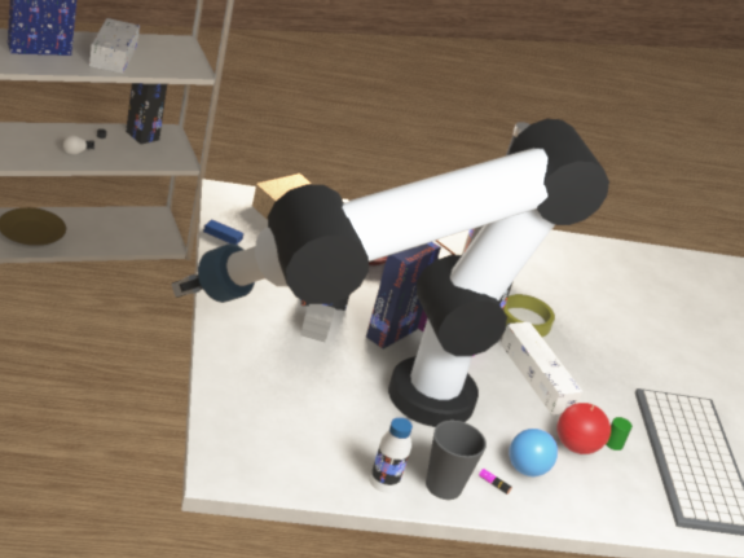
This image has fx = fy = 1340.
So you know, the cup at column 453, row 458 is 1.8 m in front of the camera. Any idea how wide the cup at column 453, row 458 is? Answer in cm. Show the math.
Distance = 180.0 cm (as stated)
Endpoints: (429, 456), (477, 464)
Size in the image = √((477 - 429)² + (464 - 456)²) = 49 px
True size = distance × size in the image / focal length = 180.0 × 49 / 1340 = 6.6 cm
